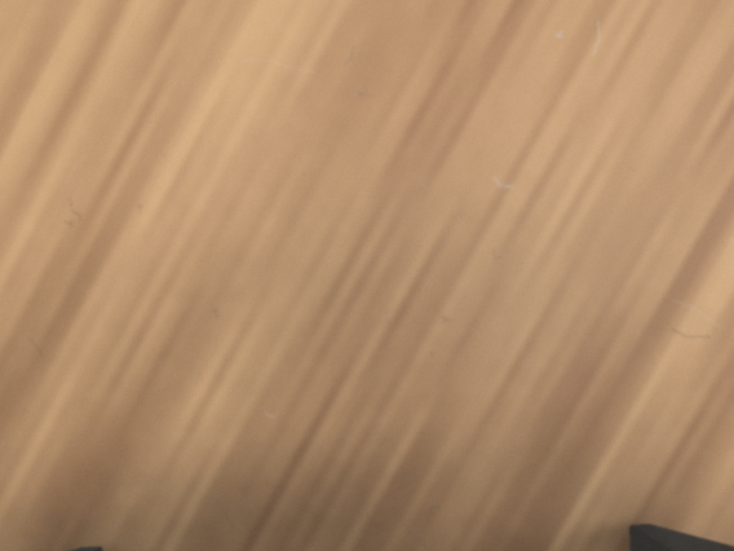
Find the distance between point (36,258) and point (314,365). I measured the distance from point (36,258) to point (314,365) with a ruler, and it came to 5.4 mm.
Roughly 5.4 centimeters. The 5.4 mm figure must have the wrong number or unit.

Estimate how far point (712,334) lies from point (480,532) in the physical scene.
5.7 centimeters.

